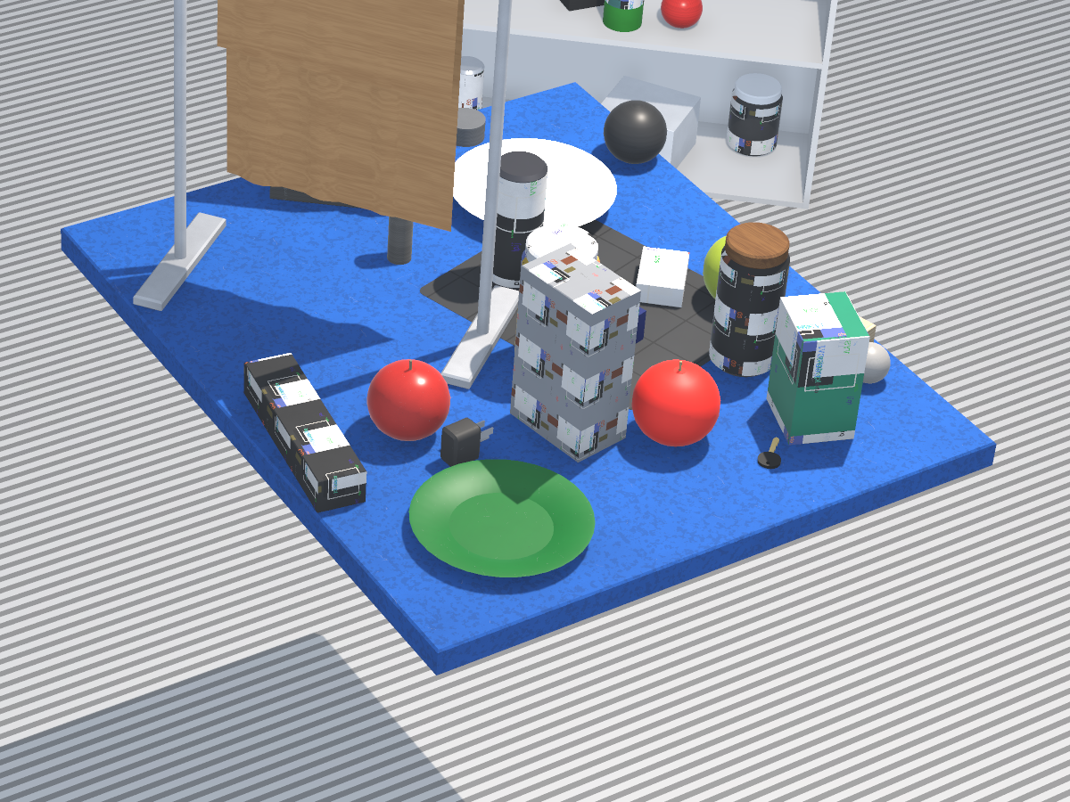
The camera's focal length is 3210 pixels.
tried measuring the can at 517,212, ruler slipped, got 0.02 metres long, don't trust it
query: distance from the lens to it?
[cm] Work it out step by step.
Physical span ≈ 14.0 cm
Edges: (515, 289), (525, 151)
Span in the image = √((525 − 515)² + (289 − 151)²) = 138 px
Depth = focal length × physical span / span in the image = 3210 × 14.0 / 138 = 325.7 cm
